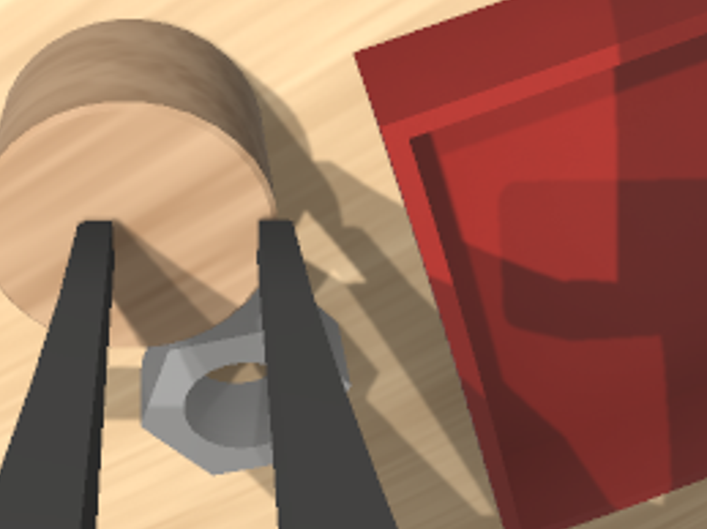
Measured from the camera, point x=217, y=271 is 14.8 cm away.
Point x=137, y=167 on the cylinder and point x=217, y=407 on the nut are 6.9 cm apart.
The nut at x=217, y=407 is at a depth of 19.2 cm.
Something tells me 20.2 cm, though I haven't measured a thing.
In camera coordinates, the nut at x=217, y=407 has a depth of 19.2 cm.
